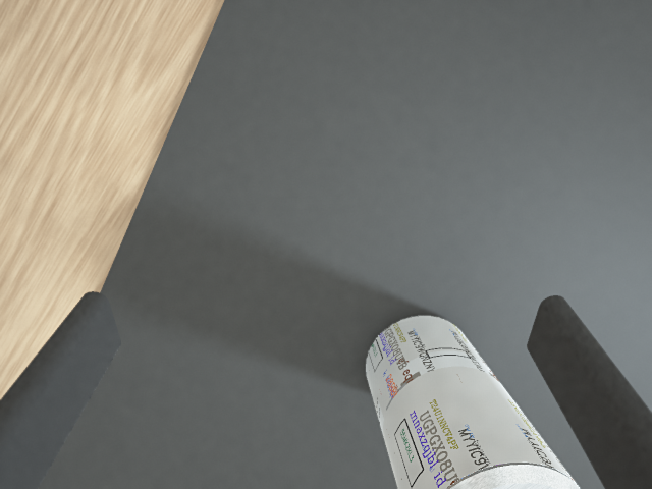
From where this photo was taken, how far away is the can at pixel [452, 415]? about 7.1 inches
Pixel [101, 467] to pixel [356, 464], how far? about 6.5 inches
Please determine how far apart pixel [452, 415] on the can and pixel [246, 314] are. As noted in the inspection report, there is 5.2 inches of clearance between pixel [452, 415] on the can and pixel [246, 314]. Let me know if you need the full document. 5.2 inches
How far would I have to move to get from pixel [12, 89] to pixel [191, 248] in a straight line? about 4.6 inches
